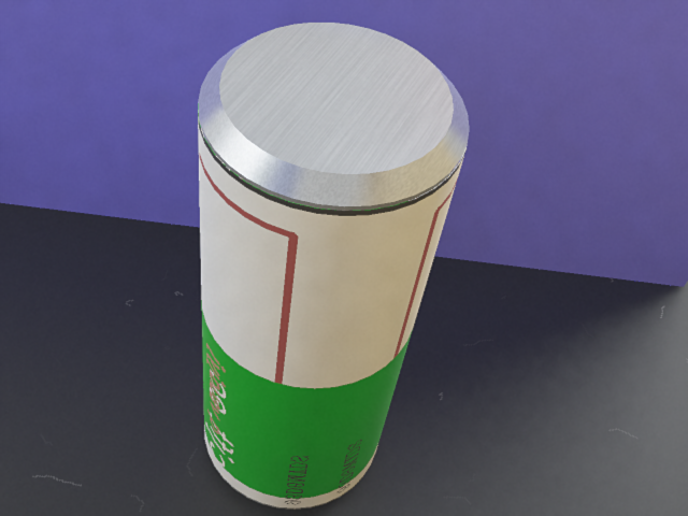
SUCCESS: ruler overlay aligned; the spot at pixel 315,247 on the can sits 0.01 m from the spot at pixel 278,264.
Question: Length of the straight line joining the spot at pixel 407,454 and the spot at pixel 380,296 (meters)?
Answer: Approx. 0.107 m.

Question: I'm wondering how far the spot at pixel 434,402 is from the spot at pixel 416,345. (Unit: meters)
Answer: Approx. 0.023 m.

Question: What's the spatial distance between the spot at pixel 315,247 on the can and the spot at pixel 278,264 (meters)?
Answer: 0.01 m.

